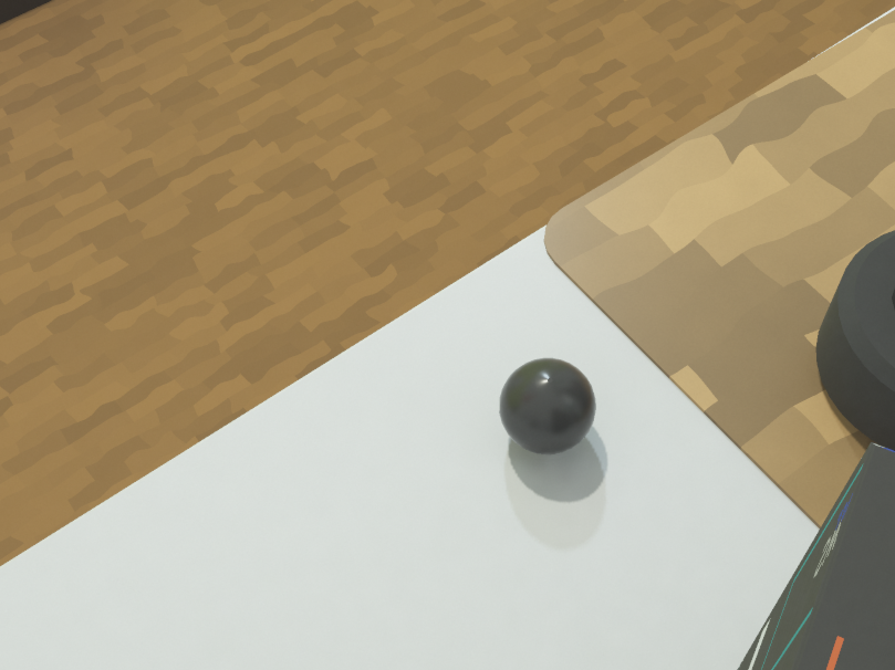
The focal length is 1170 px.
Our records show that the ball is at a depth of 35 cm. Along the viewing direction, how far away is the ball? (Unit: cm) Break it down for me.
Distance from the camera ≈ 35.0 cm (your figure)
No estimate is needed, so the answer is 35.0 cm.
